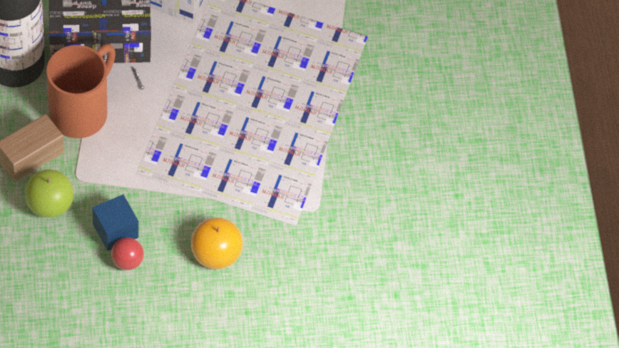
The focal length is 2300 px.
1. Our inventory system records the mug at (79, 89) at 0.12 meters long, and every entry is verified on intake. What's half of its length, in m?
That would be 0.06 meters.
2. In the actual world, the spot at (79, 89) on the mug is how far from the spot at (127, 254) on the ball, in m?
Straight line: 0.27 meters.
